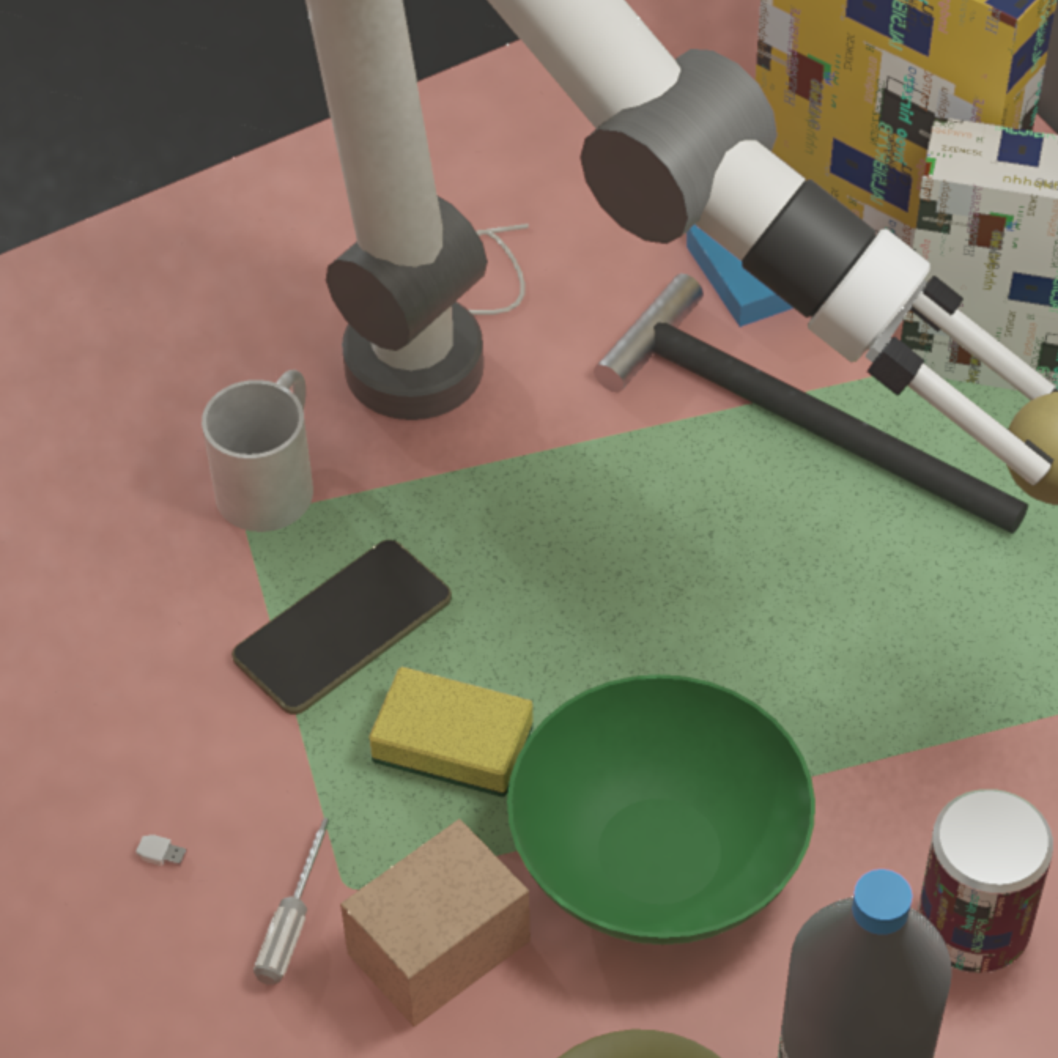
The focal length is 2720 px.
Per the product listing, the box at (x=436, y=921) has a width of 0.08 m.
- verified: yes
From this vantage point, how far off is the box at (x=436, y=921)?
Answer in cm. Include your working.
Real span ≈ 8.0 cm (as stated)
Endpoints: (366, 973), (506, 869)
Span in pixels = √((506 - 366)² + (973 - 869)²) = 174 px
Distance from the camera = focal length · real span / span in pixels = 2720 · 8.0 / 174 = 125.1 cm
